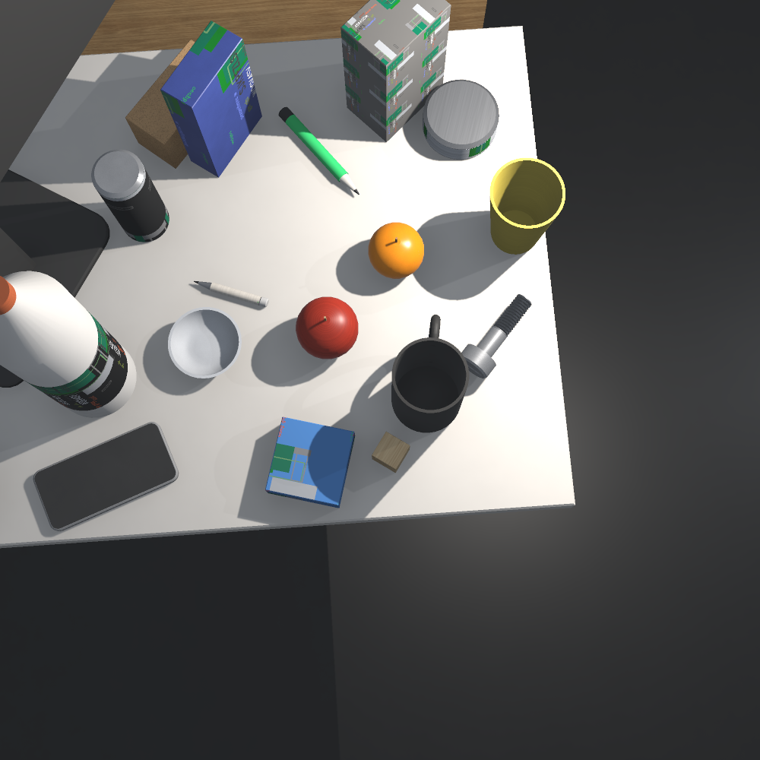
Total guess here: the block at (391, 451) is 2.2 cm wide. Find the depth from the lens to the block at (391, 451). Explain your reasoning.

Real size ≈ 3.0 cm
Edge pixels: (378, 444), (403, 459)
Apparent size = √((403 − 378)² + (459 − 444)²) = 29 px
Focal length ≈ 1050 px
Depth = focal length × real size / apparent size = 1050 × 3.0 / 29 = 108.6 cm
